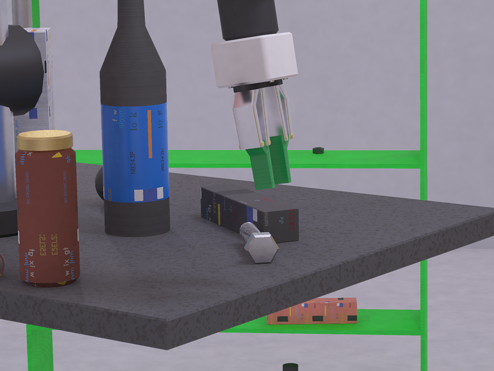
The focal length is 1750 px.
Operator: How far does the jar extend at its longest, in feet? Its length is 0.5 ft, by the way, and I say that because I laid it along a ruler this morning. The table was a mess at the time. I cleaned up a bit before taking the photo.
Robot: It's 0.5 ft long.
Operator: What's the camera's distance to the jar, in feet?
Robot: Depth: 5.5 ft.
